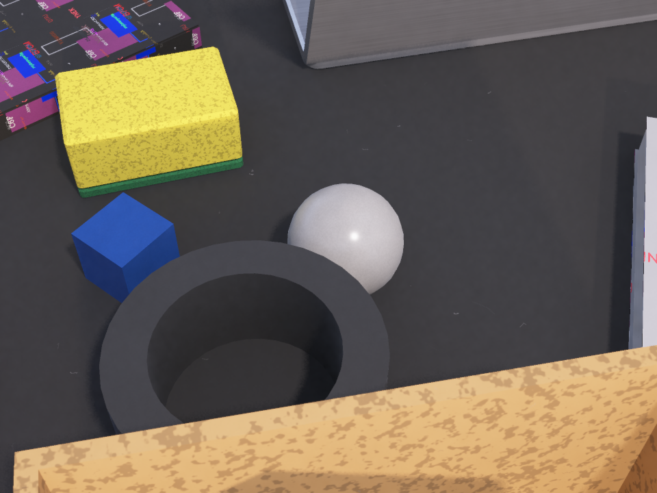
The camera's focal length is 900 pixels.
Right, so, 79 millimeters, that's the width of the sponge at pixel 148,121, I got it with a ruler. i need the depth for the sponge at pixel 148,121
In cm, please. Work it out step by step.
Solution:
Actual span ~ 7.9 cm (from the question)
Opposite edges: (63, 136), (236, 107)
Apparent span = sqrt((236 - 63)**2 + (136 - 107)**2) = 175 px
Distance from the camera = focal length * actual span / apparent span = 900 * 7.9 / 175 = 40.6 cm
